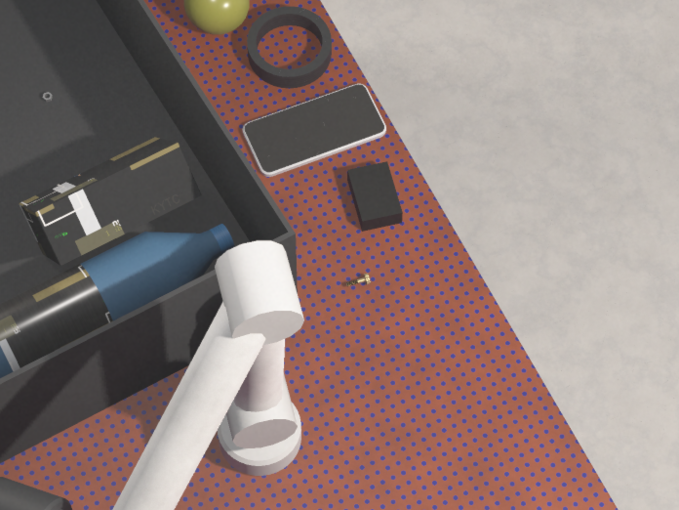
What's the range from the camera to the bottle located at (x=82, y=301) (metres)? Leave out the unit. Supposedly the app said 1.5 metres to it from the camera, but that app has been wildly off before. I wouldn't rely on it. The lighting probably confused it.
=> 2.07
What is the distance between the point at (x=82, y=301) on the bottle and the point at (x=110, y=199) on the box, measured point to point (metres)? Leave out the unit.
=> 0.11
